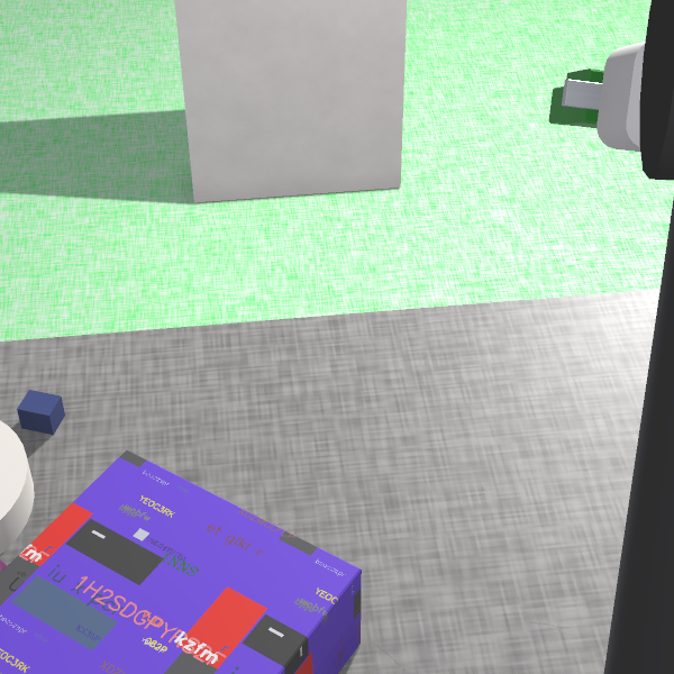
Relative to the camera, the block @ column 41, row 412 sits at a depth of 782 mm.
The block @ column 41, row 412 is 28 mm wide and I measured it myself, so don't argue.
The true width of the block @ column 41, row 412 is 28 mm.
